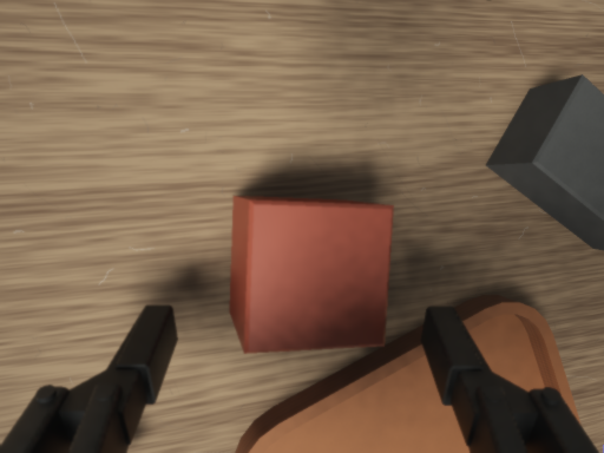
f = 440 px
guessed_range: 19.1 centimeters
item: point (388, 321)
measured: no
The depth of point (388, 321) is 20.1 centimeters.
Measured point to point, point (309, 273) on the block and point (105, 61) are 10.8 centimeters apart.
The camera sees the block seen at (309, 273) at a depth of 13.8 centimeters.
